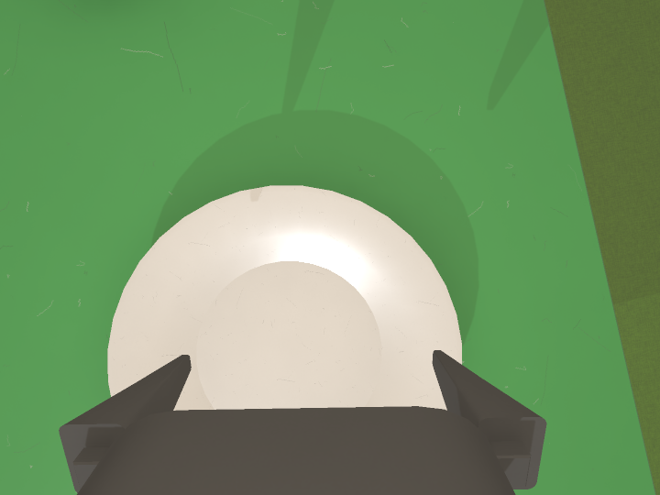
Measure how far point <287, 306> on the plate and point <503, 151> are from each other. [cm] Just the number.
14.5
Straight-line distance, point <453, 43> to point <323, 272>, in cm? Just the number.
14.4
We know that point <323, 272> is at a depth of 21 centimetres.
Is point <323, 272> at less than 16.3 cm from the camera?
Nope
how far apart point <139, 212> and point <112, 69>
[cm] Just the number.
7.7
